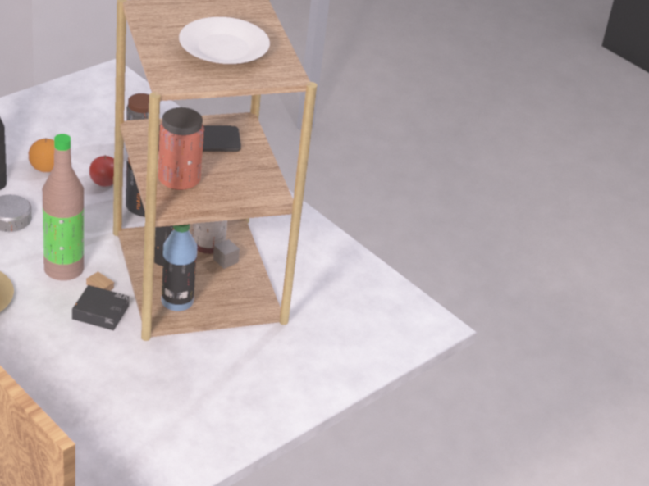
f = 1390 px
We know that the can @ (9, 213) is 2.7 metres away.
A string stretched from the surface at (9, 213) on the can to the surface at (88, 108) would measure 0.45 metres.
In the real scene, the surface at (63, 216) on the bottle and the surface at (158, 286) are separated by 0.23 metres, point to point.
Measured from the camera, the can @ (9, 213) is 2.7 metres away.
